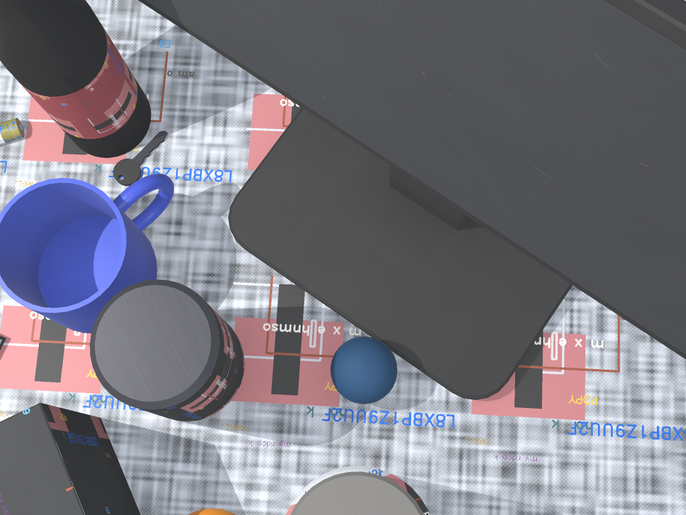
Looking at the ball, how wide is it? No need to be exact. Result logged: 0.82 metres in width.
About 0.04 metres, going by the photo. Is 0.82 metres a typo?
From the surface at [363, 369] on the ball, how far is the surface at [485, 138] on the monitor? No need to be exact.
0.21 metres
